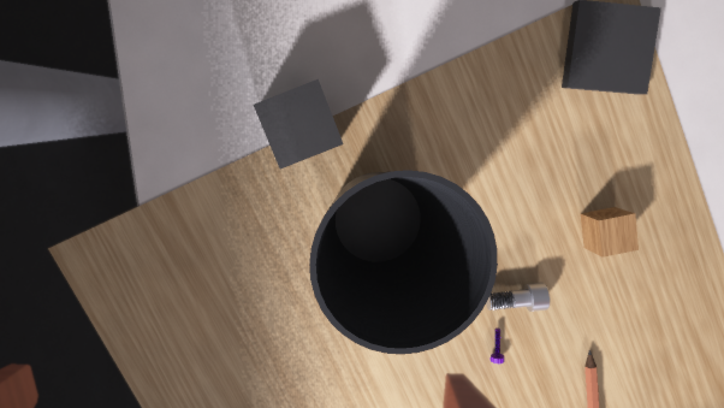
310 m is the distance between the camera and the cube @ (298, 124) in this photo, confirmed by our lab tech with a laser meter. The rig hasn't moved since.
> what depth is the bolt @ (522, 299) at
367 mm
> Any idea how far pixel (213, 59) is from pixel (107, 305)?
173 mm
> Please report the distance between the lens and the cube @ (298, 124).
Roughly 311 mm. The 310 m figure must have the wrong number or unit.
